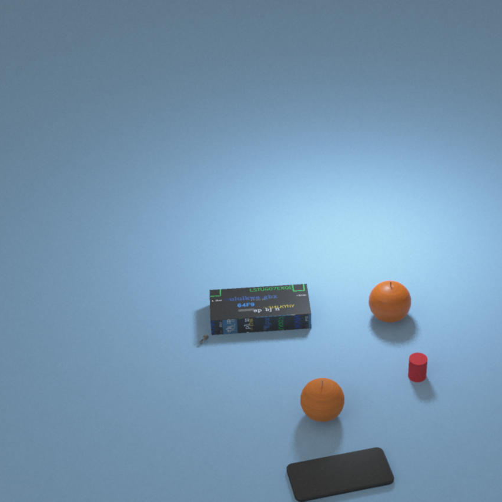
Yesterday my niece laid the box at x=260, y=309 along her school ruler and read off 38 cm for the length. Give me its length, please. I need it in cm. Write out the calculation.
Actual size = 38.0 cm (as stated)
There's nothing to calculate: the length is 38.0 cm.
